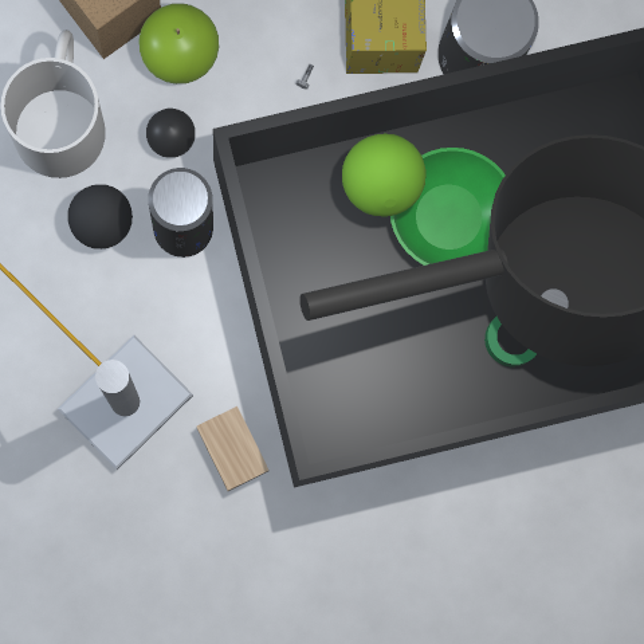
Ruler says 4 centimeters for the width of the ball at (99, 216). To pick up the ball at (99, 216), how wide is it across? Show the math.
Real size ~ 4.0 cm (your figure)
No estimate is needed, so the answer is 4.0 cm.
